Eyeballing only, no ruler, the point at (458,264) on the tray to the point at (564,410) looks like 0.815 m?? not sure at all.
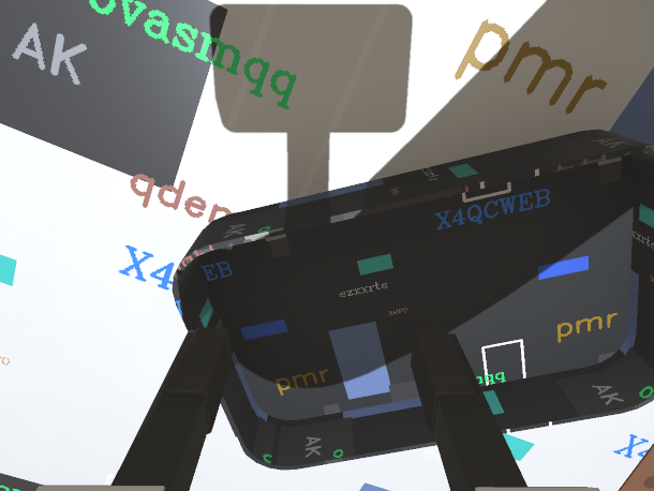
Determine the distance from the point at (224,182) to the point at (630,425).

Around 0.249 m

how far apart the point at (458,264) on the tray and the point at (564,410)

Around 0.083 m

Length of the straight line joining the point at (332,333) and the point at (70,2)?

Around 0.169 m

